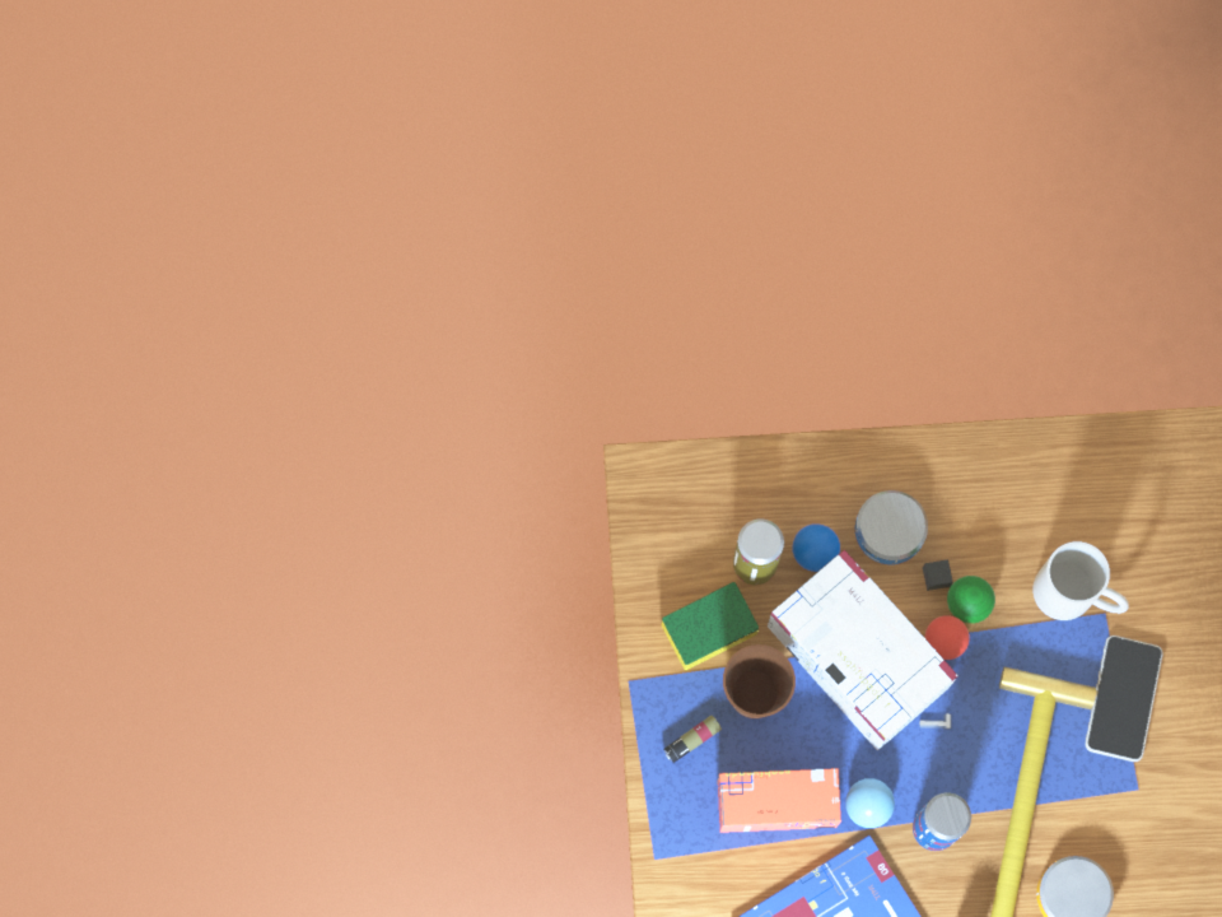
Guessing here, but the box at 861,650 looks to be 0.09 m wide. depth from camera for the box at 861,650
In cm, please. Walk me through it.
Real size ≈ 12.8 cm
Opposite edges: (820, 685), (902, 613)
Apparent size = √((902 - 820)² + (685 - 613)²) = 109 px
Focal length ≈ 2760 px
Depth = focal length · real size / apparent size = 2760 · 12.8 / 109 = 324.1 cm
